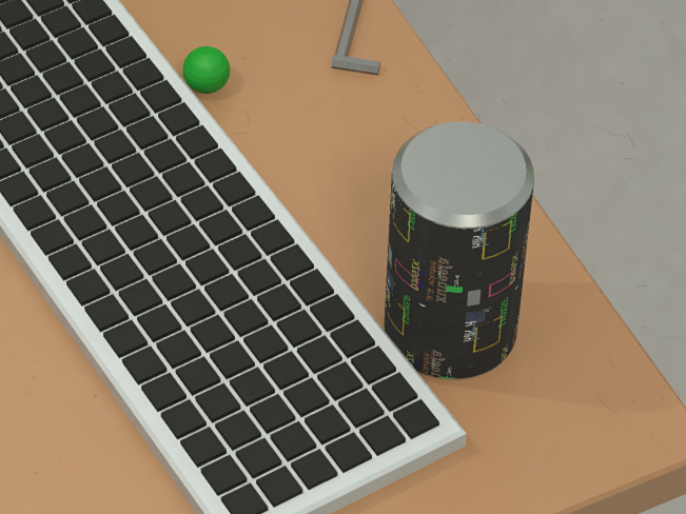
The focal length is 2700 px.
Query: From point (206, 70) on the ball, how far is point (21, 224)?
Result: 0.14 meters
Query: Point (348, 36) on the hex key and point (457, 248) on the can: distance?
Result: 0.26 meters
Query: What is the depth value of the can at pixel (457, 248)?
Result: 1.24 meters
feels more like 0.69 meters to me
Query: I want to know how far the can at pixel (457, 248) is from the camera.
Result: 1.24 meters
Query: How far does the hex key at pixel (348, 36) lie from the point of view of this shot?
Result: 1.46 meters
